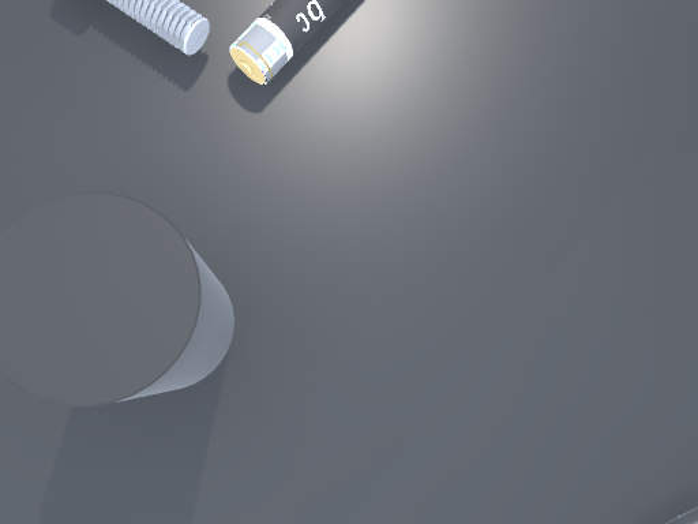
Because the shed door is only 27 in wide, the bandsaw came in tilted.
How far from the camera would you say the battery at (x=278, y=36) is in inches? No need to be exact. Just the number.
7

